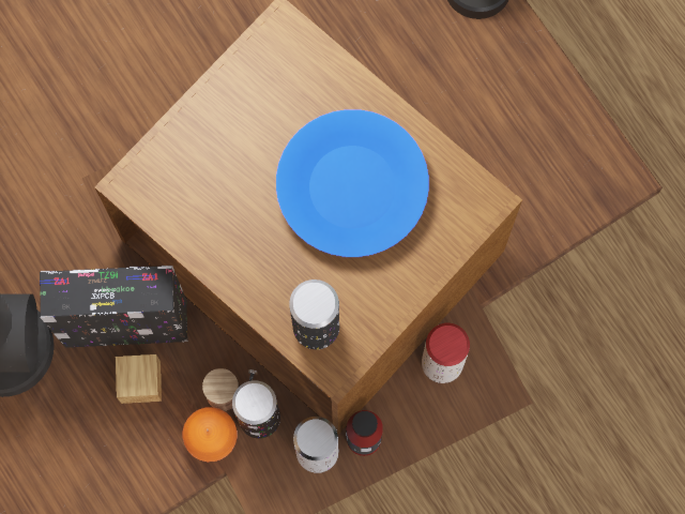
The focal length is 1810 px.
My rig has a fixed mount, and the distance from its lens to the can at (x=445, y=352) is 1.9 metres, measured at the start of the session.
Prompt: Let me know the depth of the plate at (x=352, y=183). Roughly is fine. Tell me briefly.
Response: Depth: 1.8 metres.

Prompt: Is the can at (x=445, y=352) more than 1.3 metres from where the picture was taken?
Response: yes

